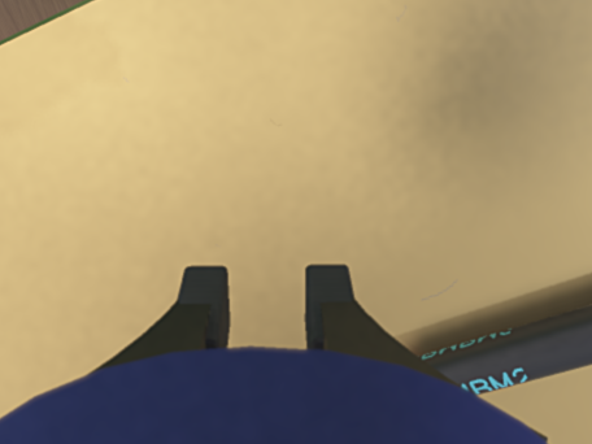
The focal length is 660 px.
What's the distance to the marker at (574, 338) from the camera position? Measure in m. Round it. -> I'd say 0.22 m.
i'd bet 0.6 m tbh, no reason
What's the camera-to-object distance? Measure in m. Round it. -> The marker at (574, 338) sits about 0.22 m away.
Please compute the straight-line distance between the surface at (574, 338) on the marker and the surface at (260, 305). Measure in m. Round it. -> Close to 0.12 m.
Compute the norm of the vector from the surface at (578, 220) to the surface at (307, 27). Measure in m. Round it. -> I'd say 0.11 m.
